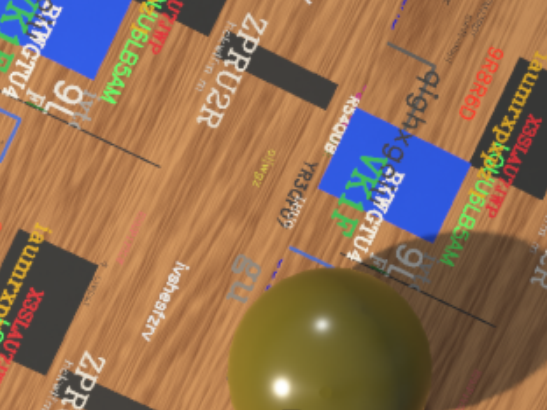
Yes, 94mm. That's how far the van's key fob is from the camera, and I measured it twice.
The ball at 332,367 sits 169mm from the camera.
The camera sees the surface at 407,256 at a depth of 236mm.
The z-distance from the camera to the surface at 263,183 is 247mm.
